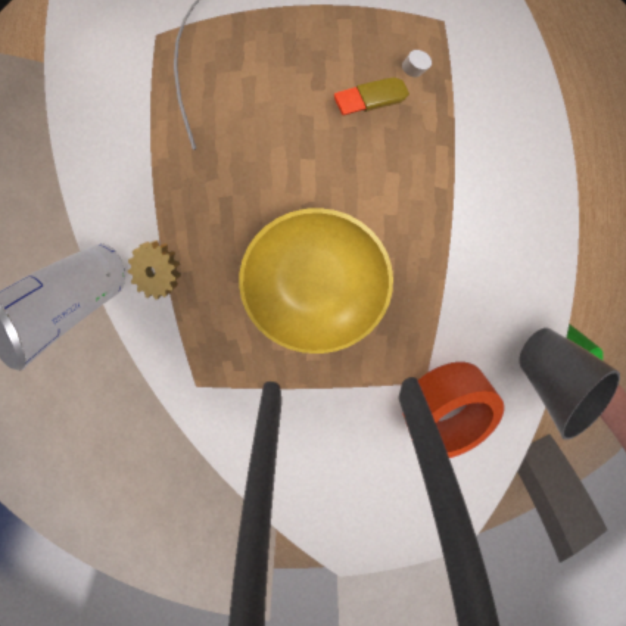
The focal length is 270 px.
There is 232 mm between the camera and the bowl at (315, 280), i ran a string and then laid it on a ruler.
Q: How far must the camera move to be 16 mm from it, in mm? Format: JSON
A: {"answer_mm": 216}
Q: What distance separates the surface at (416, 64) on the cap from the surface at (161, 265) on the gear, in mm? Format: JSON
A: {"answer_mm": 271}
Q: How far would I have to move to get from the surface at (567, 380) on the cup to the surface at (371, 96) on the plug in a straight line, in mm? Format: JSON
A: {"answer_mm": 310}
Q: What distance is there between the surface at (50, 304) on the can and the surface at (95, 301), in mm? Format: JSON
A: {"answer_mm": 54}
